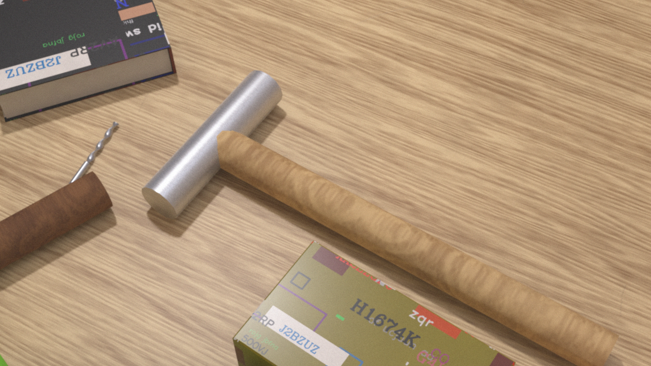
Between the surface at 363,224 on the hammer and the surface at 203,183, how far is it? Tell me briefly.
About 104 mm apart.

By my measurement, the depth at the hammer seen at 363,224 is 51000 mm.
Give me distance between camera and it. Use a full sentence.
About 522 mm, going by the photo. Is 51000 mm a typo?

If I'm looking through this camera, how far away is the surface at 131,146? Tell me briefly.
Depth: 586 mm.

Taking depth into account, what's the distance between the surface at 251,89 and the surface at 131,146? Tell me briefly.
Straight line: 86 mm.

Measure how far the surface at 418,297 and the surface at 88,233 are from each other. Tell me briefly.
It comes to 202 mm.

